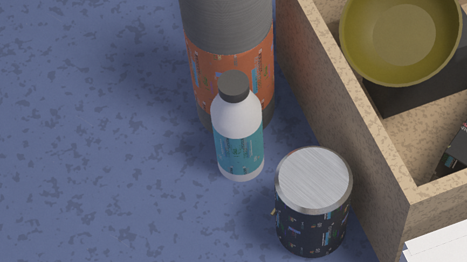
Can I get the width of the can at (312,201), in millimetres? around 70 mm
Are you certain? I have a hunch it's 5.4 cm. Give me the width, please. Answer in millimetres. around 70 mm
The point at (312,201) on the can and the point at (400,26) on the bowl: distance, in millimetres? around 222 mm
